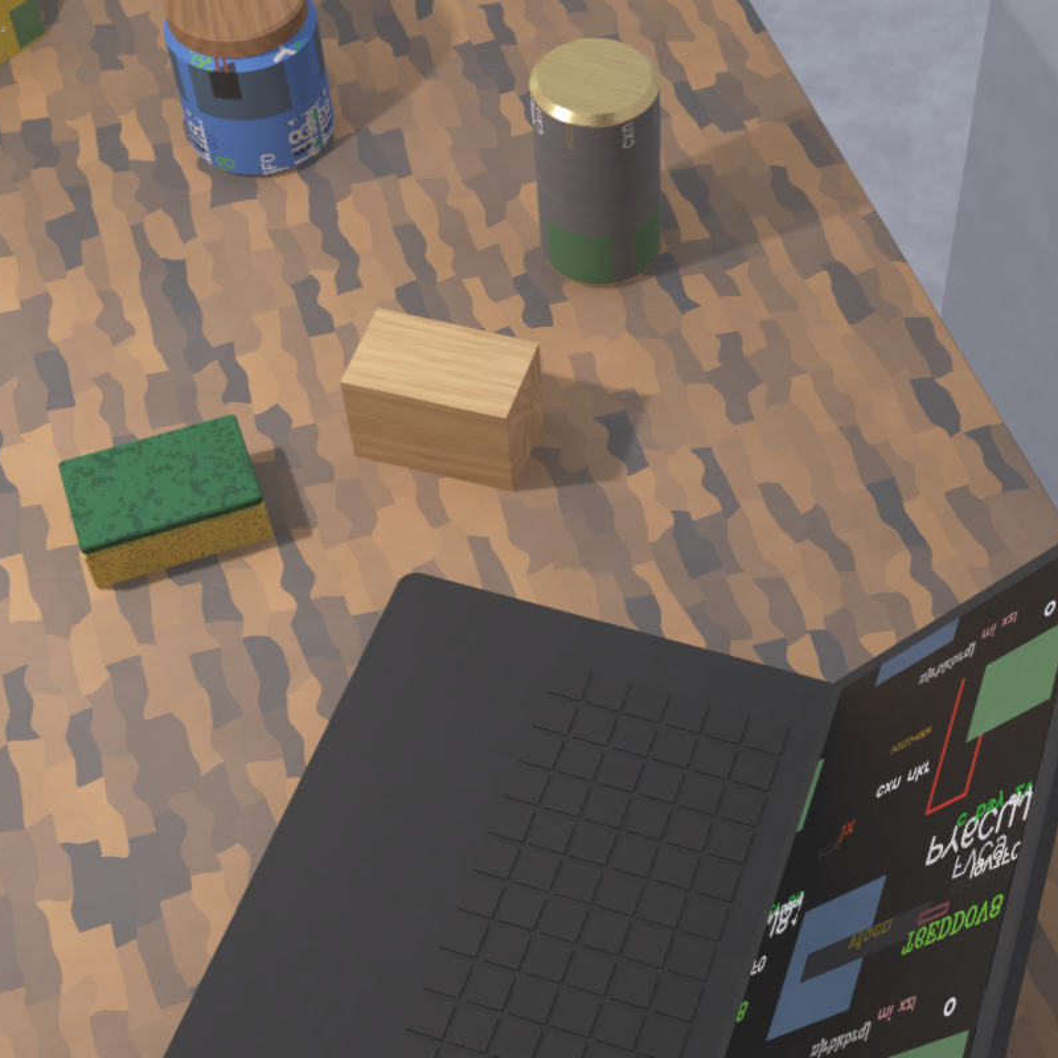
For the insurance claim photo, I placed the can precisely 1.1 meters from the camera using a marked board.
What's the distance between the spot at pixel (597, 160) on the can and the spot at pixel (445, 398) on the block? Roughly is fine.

I get 0.16 meters.

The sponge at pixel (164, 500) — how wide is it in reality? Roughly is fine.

0.09 meters

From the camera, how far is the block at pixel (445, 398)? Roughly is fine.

Depth: 1.05 meters.

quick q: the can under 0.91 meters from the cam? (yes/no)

No.

